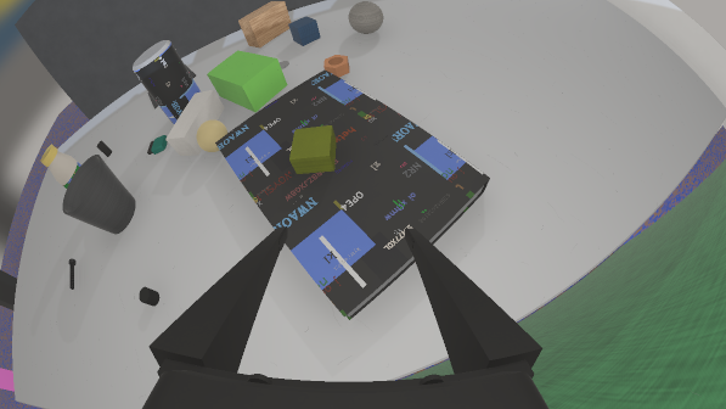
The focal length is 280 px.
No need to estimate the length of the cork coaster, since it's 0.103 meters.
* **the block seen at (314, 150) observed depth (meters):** 0.23
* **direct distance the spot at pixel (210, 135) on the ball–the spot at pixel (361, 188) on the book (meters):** 0.19
